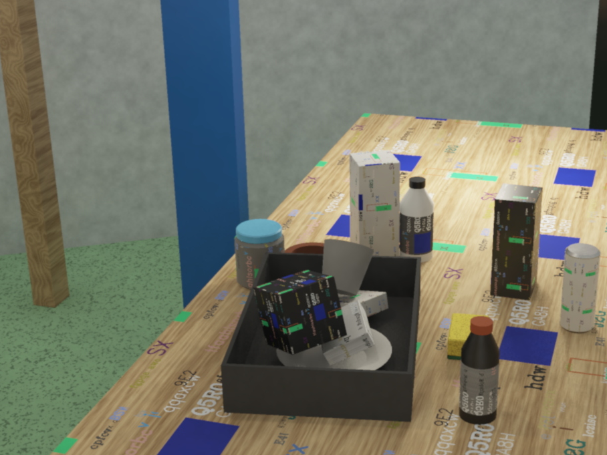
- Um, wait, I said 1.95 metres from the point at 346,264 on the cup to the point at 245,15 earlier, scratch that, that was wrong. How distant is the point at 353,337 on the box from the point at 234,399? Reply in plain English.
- I get 0.21 metres.
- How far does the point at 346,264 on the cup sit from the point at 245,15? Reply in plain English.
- The distance is about 2.57 metres.
